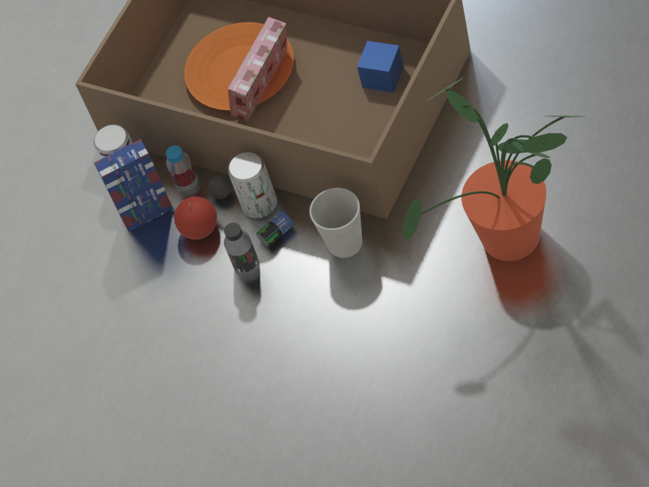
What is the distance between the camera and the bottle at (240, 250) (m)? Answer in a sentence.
The bottle at (240, 250) sits 3.03 m from the camera.
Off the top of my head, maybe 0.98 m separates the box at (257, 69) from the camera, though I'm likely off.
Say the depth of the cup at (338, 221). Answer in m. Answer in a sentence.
The cup at (338, 221) sits 3.09 m from the camera.
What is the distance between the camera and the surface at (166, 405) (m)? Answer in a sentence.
The depth at the surface at (166, 405) is 2.98 m.
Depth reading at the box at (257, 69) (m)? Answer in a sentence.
Relative to the camera, the box at (257, 69) sits at a depth of 3.21 m.
